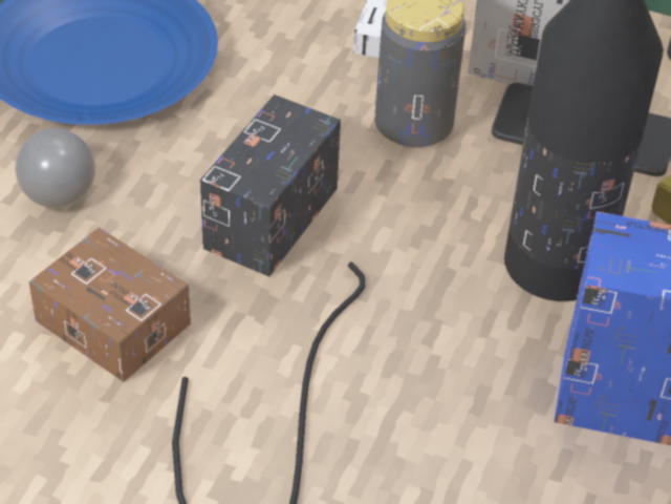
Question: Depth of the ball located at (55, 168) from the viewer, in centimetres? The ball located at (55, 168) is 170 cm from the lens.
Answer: 170 cm.

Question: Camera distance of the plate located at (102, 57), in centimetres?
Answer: 195 cm.

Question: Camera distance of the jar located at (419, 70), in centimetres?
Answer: 176 cm.

